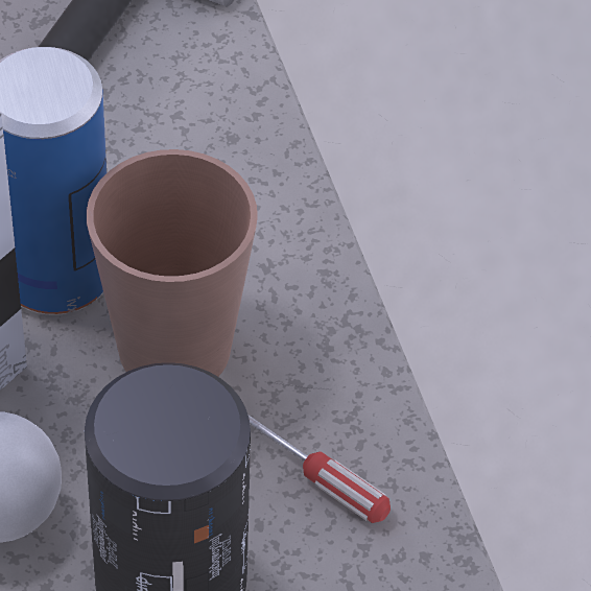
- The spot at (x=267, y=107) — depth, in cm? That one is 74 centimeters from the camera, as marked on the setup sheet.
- According to the information above, 74 centimeters.
